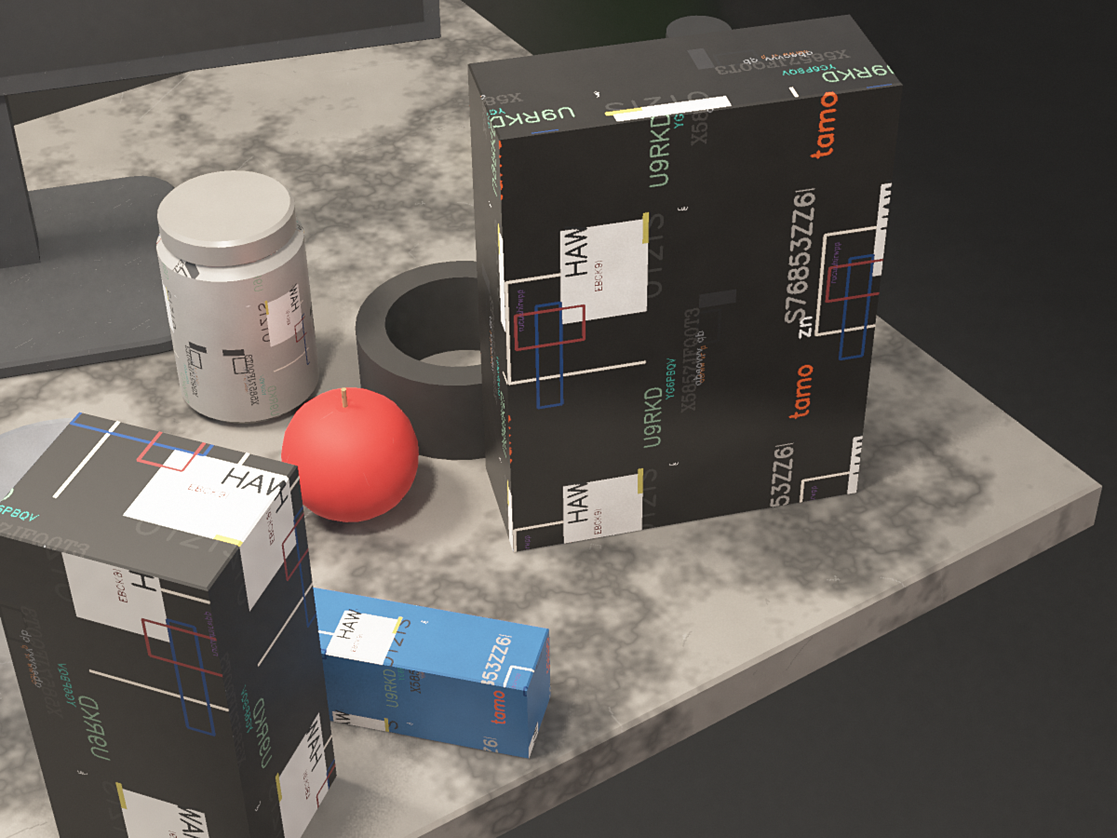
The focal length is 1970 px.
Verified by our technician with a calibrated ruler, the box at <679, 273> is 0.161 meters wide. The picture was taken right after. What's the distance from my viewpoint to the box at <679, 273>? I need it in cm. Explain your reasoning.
Real size: about 16.1 cm (given)
Endpoints: (477, 292), (881, 274)
Size in pixels = sqrt((881 - 477)^2 + (292 - 274)^2) = 404 px
Distance = focal length * real size / size in pixels = 1970 * 16.1 / 404 = 78.5 cm
